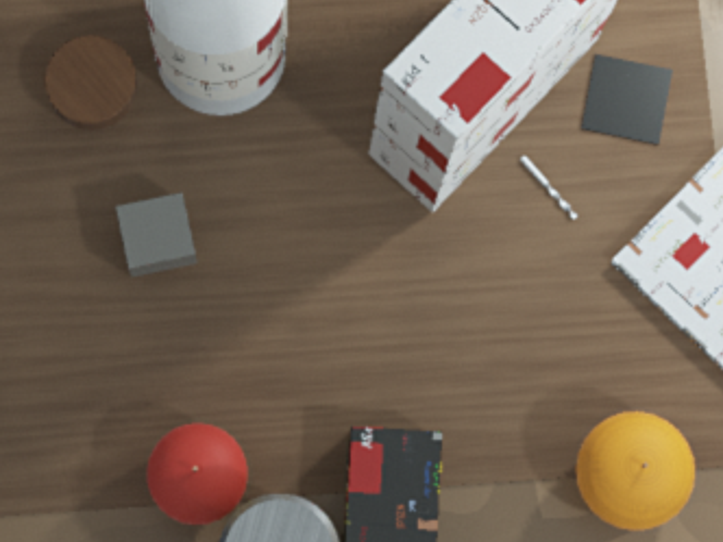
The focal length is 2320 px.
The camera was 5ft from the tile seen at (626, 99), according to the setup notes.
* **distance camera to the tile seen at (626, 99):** 5ft
